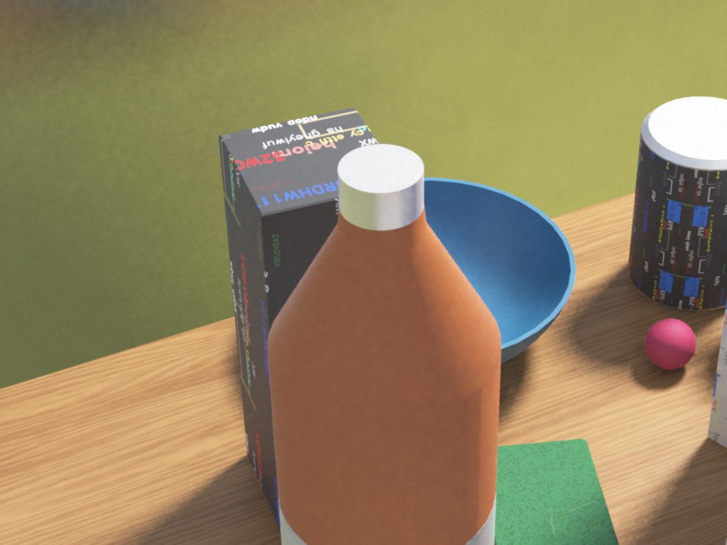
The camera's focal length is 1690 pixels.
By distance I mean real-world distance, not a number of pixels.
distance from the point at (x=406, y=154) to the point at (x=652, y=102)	0.812 m
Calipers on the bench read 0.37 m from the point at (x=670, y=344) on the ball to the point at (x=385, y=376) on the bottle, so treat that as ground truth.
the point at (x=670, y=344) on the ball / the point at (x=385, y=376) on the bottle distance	0.37 m
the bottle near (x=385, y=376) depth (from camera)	0.567 m
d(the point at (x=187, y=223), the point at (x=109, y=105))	0.117 m
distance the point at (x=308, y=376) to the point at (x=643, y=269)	0.42 m
